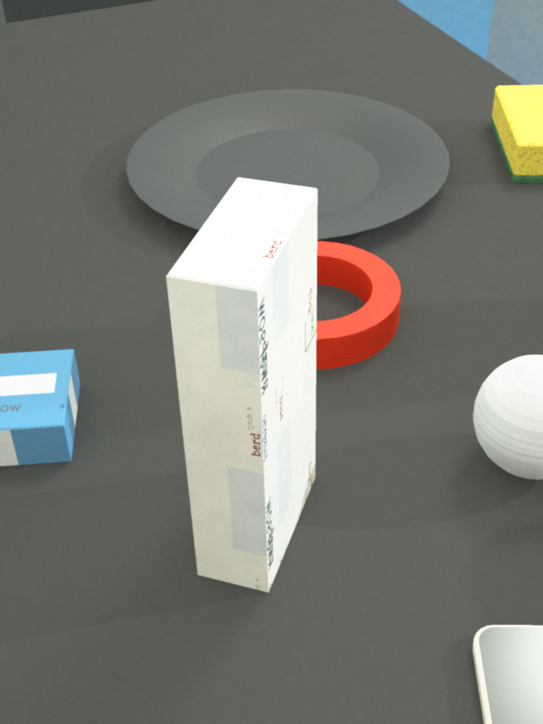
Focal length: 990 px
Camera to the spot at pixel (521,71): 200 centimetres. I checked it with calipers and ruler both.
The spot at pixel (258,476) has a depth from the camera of 42.8 centimetres.
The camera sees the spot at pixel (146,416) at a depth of 57.8 centimetres.
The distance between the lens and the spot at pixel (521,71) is 200 centimetres.
